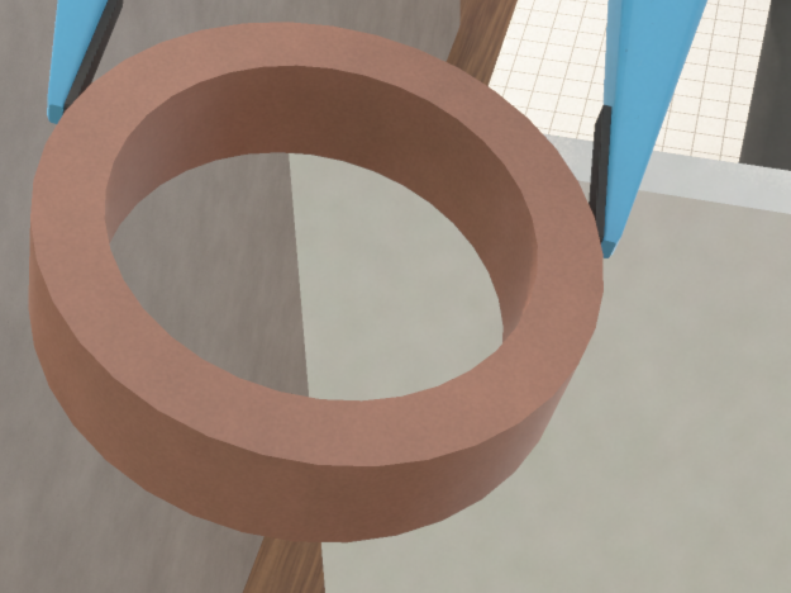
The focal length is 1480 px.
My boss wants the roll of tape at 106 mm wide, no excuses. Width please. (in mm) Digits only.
95
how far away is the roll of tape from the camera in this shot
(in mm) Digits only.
227
